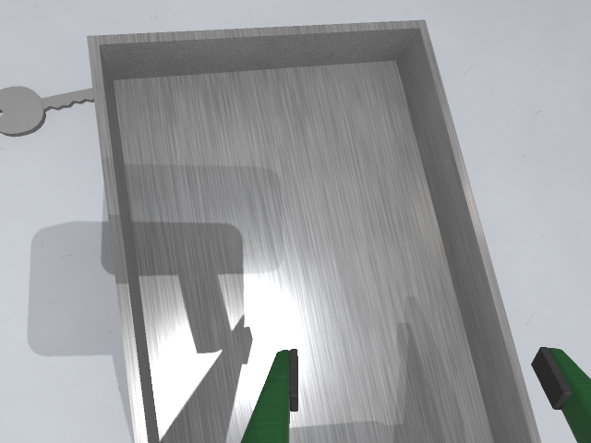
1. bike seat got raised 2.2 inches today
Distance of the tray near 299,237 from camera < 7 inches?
No
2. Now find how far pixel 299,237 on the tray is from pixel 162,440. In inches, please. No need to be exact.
4
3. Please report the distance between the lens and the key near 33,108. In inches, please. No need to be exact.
8
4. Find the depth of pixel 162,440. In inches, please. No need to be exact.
7
